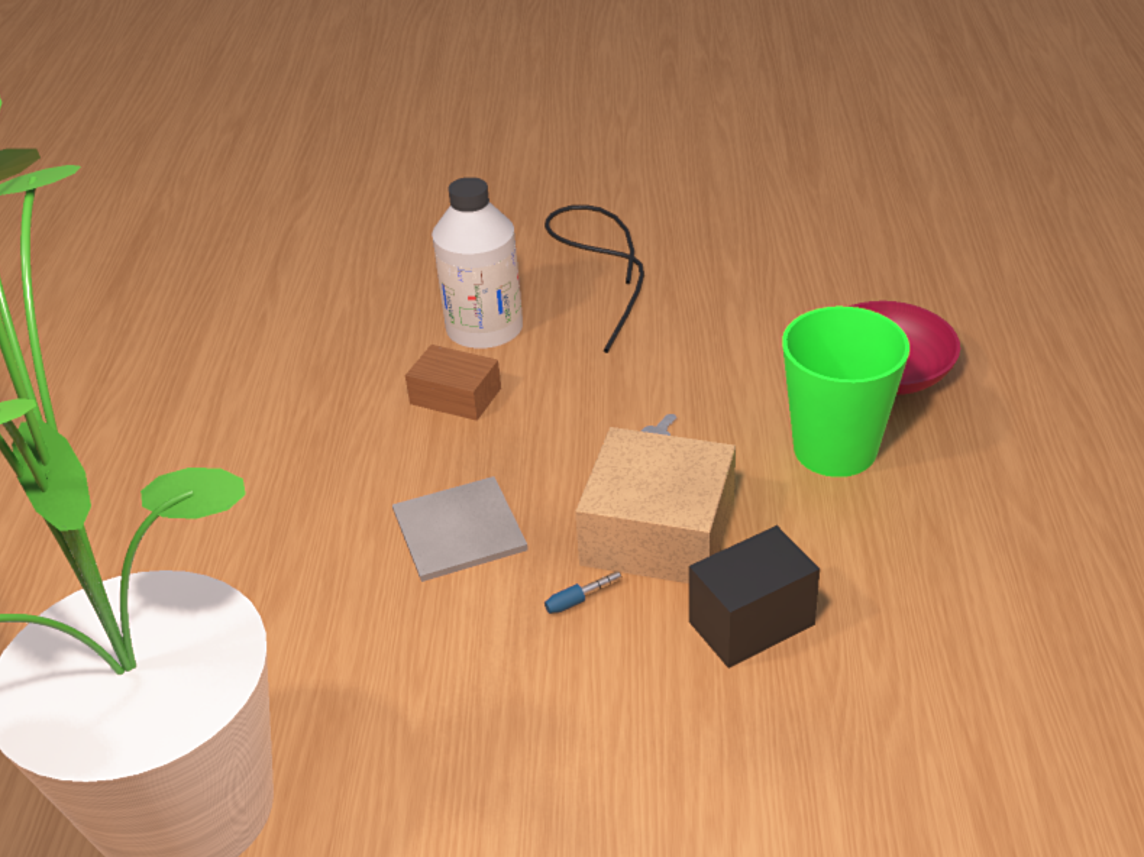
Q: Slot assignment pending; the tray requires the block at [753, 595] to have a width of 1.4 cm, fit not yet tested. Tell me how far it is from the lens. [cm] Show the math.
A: Real size ≈ 8.7 cm
Edge pixels: (692, 625), (814, 564)
Size in the image = √((814 - 692)² + (625 - 564)²) = 136 px
Focal length ≈ 1360 px
Distance = focal length · real size / size in the image = 1360 · 8.7 / 136 = 87.0 cm
